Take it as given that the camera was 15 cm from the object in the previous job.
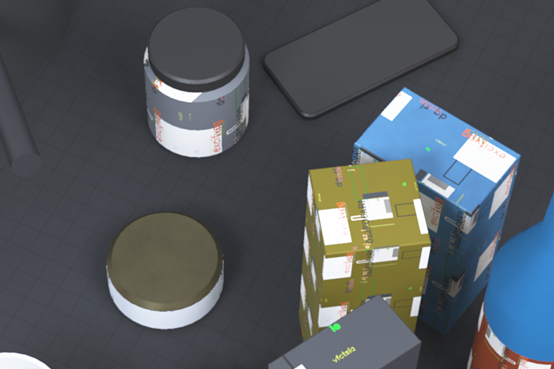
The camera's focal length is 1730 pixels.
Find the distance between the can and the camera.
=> 125 cm.
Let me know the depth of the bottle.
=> 104 cm.
